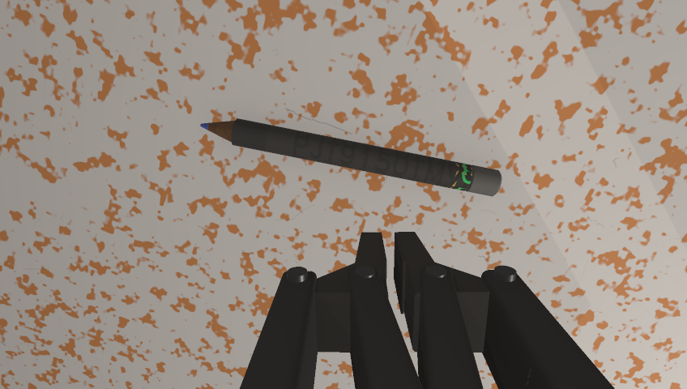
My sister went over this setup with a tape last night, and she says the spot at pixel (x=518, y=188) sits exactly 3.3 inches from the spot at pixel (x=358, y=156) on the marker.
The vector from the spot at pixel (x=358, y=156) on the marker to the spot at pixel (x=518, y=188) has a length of 3.3 inches.
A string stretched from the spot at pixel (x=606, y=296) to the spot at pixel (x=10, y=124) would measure 12.9 inches.
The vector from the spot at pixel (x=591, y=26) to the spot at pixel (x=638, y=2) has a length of 0.8 inches.
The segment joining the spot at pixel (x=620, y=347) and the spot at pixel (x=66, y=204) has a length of 12.6 inches.
